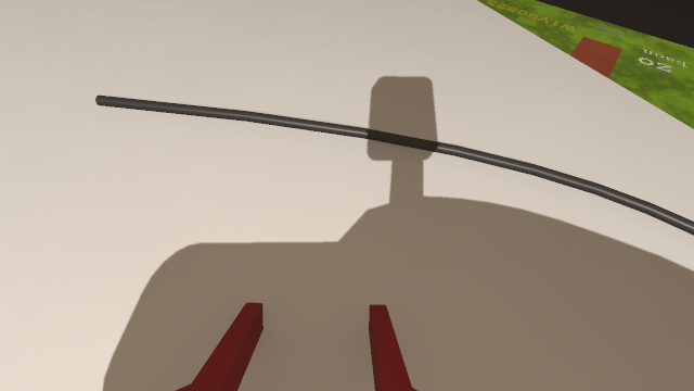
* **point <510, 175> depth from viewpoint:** 19 cm.
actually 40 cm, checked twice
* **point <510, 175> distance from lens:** 40 cm.
